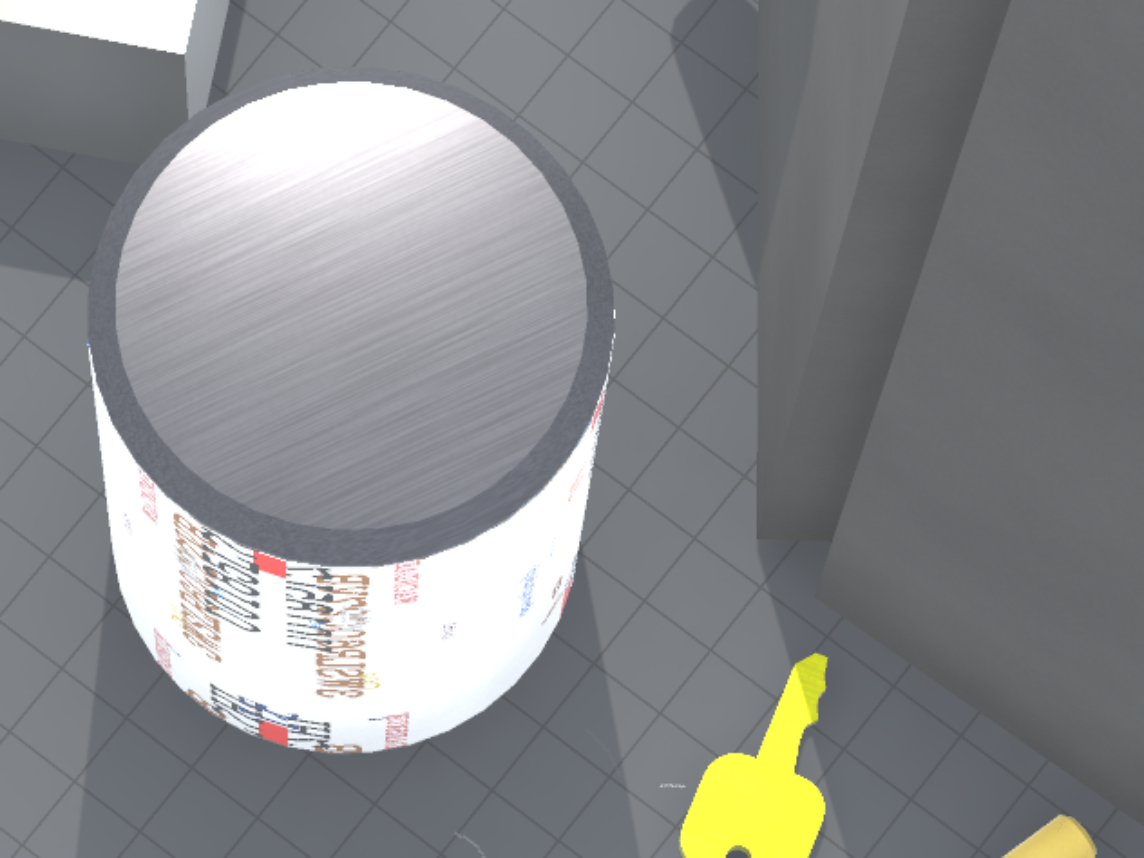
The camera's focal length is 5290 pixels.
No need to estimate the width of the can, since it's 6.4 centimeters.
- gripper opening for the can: 6.4 centimeters
